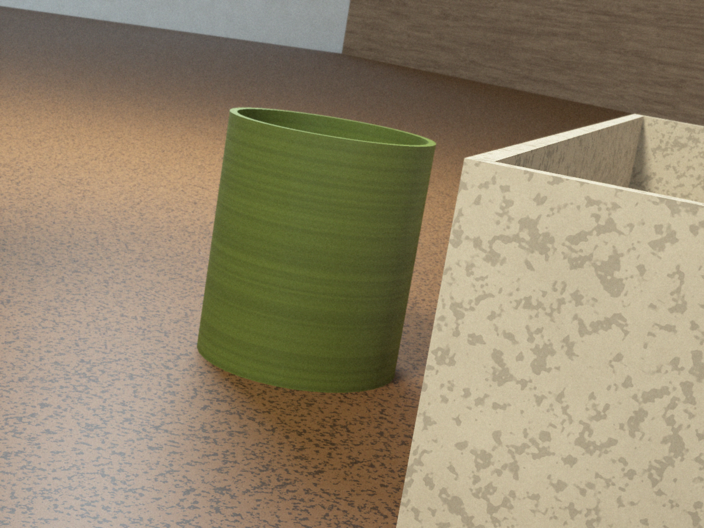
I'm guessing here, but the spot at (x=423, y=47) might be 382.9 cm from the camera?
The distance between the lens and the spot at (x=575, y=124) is 247 cm.
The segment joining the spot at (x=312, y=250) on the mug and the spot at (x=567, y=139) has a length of 12.9 cm.
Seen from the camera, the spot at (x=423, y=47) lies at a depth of 423.5 cm.
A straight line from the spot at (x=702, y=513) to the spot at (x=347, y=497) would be 14.5 cm long.
